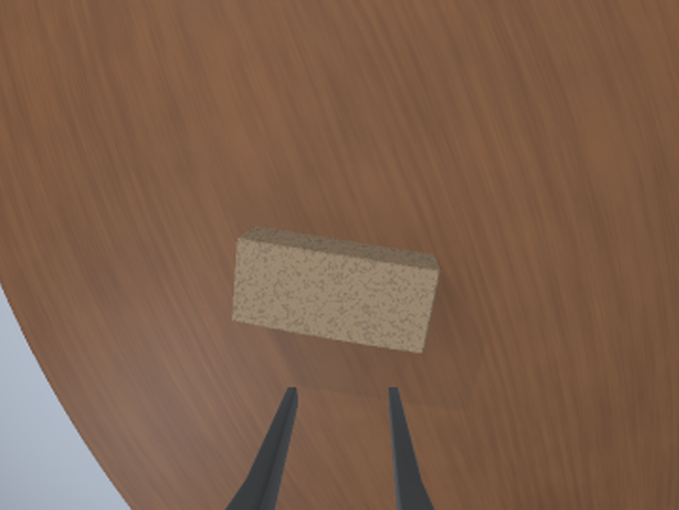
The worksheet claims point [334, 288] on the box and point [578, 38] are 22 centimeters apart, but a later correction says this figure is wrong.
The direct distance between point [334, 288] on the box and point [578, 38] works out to 19 centimeters.
